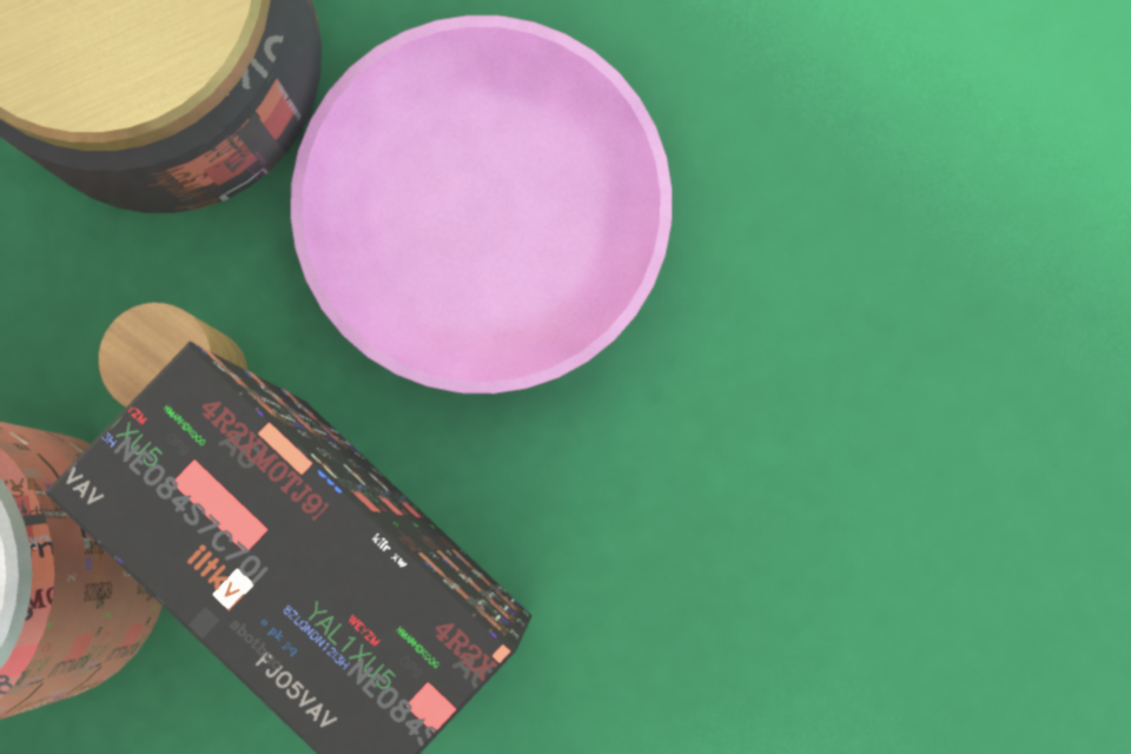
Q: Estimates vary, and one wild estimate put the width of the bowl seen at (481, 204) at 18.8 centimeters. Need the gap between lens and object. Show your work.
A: Actual size ≈ 9.9 cm
Endpoints: (291, 204), (670, 204)
Size in pixels = 670 - 291 = 379 px
Focal length ≈ 2170 px
Depth = focal length · actual size / size in pixels = 2170 · 9.9 / 379 = 56.7 cm
